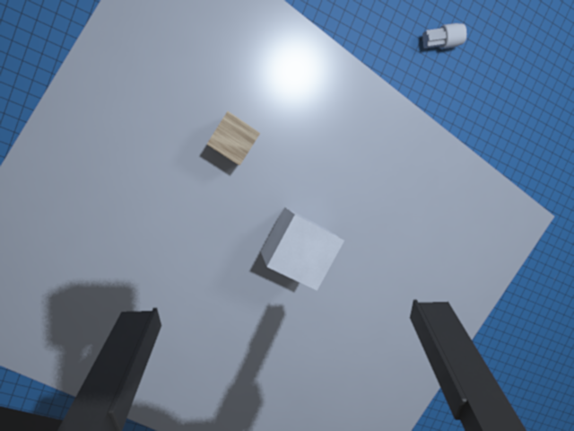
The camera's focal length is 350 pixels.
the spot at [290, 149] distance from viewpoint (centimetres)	28.3
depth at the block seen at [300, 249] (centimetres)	25.3
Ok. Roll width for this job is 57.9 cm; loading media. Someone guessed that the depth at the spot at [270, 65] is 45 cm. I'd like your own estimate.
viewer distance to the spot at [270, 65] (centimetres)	27.1
